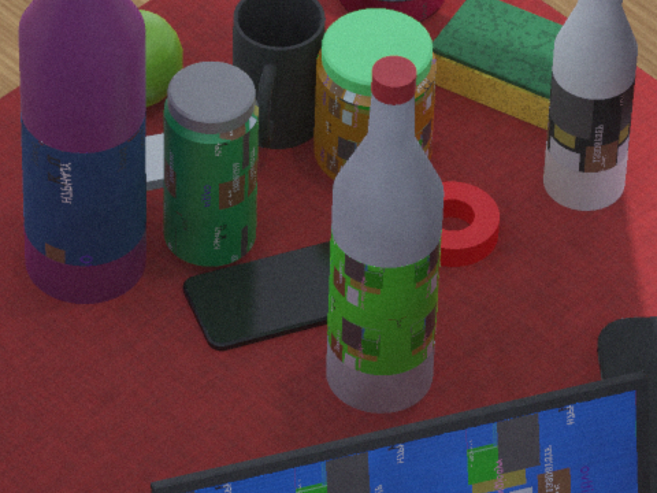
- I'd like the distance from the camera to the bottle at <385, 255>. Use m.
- 3.37 m
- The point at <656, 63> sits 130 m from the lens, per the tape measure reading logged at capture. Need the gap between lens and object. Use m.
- That 130 m doesn't fit this picture. I'd estimate 5.01 m.
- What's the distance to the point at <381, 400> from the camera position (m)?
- 3.48 m
